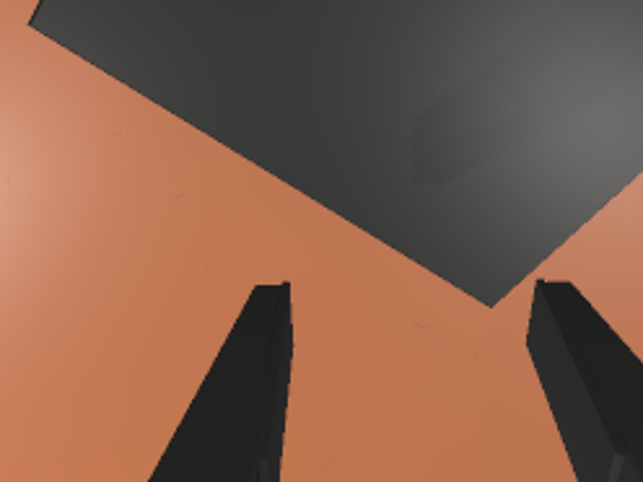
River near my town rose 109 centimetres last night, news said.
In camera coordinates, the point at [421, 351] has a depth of 19 centimetres.
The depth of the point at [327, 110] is 10 centimetres.
